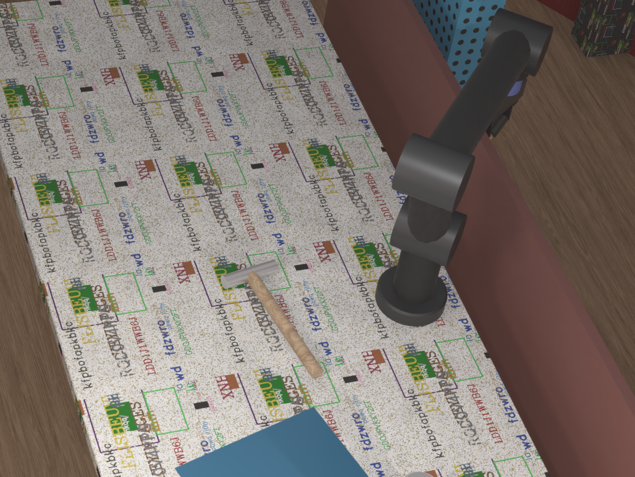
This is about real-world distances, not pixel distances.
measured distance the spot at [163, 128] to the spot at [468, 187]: 2 ft
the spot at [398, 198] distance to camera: 12 ft
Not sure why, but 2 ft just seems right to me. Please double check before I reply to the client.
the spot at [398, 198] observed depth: 12 ft
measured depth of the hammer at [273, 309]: 11 ft
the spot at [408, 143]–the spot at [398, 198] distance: 2 ft
